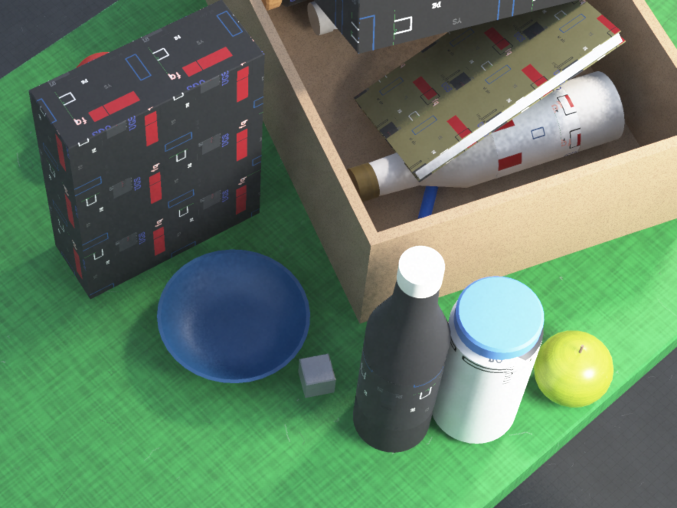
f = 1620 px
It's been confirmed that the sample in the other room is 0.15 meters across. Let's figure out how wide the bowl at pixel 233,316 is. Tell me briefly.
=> The bowl at pixel 233,316 has a width of 0.12 meters.
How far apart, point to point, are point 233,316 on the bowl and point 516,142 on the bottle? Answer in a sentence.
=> The segment joining point 233,316 on the bowl and point 516,142 on the bottle has a length of 0.27 meters.
